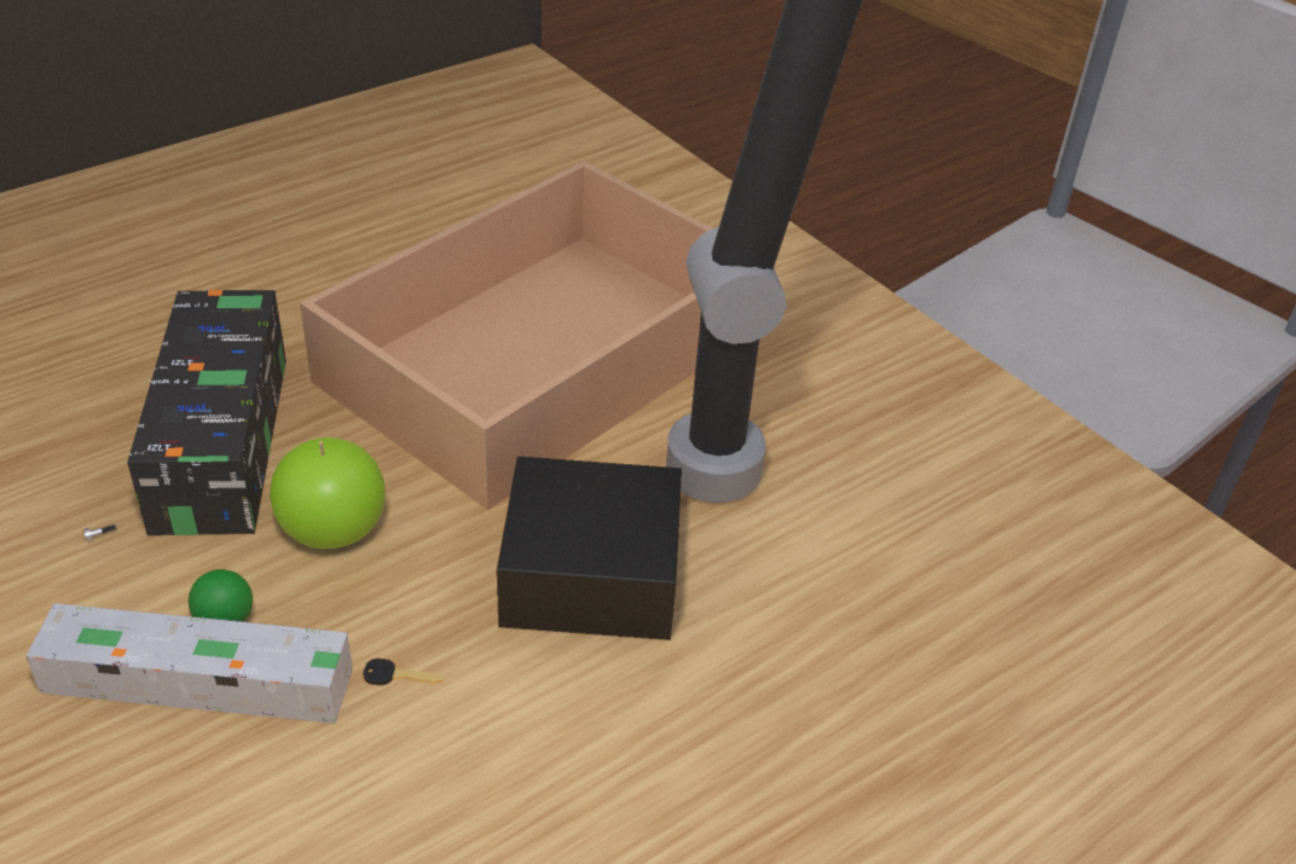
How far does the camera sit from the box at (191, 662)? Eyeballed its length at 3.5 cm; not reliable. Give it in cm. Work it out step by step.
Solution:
True span ~ 18.8 cm
Edges: (31, 646), (348, 678)
Apparent span = sqrt((348 - 31)**2 + (678 - 646)**2) = 319 px
Focal length ~ 1380 px
Distance = focal length * true span / apparent span = 1380 * 18.8 / 319 = 81.3 cm
